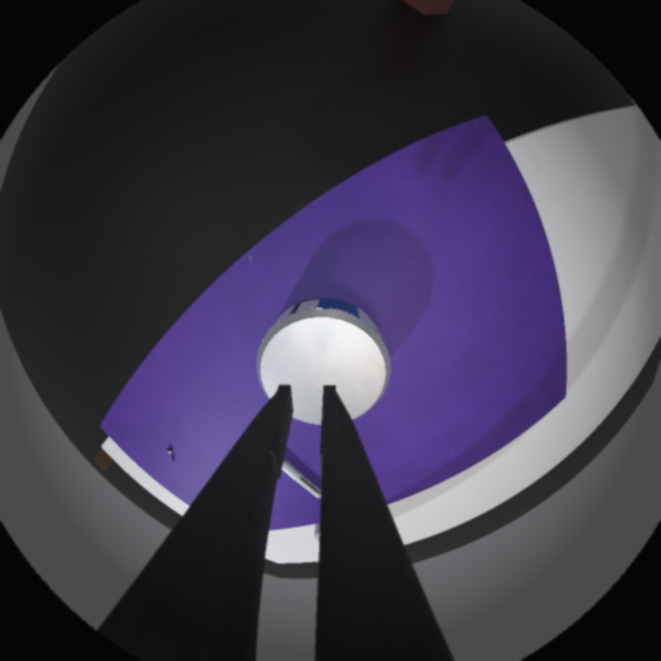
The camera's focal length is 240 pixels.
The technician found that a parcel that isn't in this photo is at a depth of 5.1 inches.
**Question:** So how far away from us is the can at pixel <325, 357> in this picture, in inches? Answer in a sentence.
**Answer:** The range from the camera to the can at pixel <325, 357> is 5.4 inches.

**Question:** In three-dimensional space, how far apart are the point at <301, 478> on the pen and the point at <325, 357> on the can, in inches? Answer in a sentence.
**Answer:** The straight-line distance between the point at <301, 478> on the pen and the point at <325, 357> on the can is 6.7 inches.

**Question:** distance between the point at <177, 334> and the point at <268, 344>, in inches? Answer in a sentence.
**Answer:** The direct distance between the point at <177, 334> and the point at <268, 344> works out to 4 inches.

